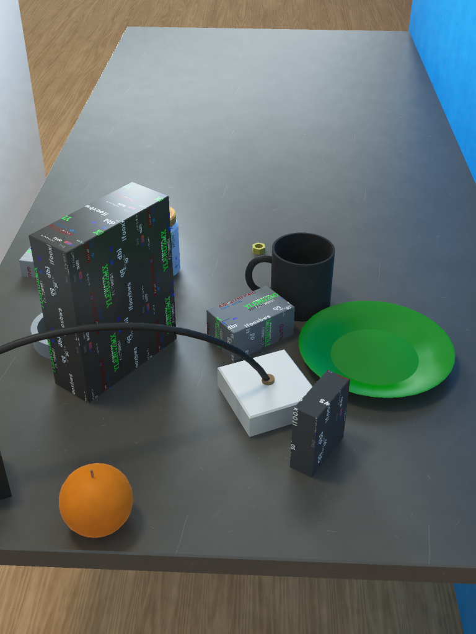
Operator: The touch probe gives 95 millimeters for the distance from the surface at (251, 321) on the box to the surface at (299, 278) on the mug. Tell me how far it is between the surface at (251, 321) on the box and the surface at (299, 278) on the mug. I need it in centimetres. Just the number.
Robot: 9.5
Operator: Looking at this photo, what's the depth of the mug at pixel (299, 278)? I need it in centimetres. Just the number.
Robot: 105.8
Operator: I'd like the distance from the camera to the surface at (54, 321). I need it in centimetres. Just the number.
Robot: 91.8
